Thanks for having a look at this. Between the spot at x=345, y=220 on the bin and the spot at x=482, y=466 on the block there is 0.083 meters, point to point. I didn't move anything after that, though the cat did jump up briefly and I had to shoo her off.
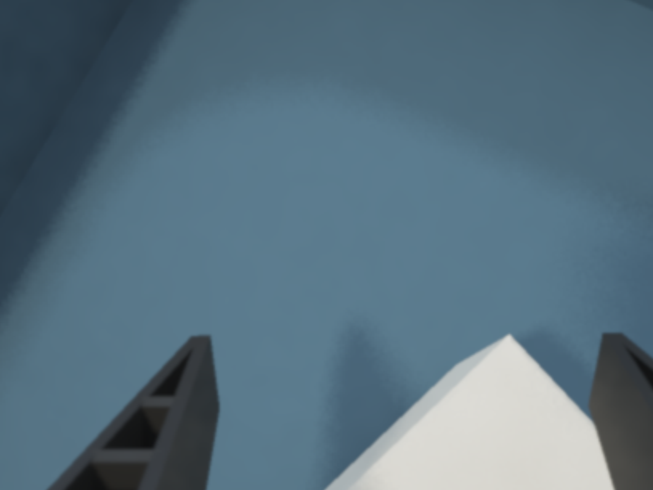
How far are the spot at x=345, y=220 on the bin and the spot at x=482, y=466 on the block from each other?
0.083 meters.

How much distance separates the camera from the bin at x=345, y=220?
~0.206 meters.

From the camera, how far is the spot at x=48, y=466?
~0.184 meters.

